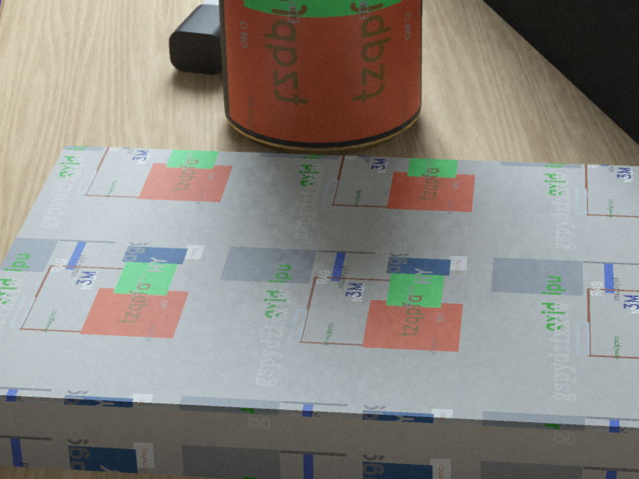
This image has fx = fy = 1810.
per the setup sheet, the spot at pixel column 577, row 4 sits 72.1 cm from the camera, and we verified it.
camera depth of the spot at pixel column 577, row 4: 72.1 cm
